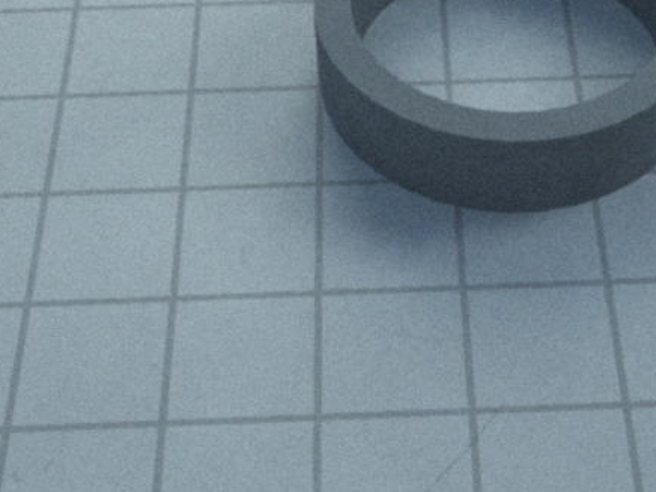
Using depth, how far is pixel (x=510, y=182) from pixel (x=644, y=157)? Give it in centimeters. Around 3.3 cm.
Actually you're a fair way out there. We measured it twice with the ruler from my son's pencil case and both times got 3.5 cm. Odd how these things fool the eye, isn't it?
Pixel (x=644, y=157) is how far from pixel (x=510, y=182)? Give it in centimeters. 3.5 cm.
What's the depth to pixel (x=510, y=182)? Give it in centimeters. Around 35.3 cm.
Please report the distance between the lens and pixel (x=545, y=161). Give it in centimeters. Around 34.7 cm.
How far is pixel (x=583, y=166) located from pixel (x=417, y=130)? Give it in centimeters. Around 4 cm.
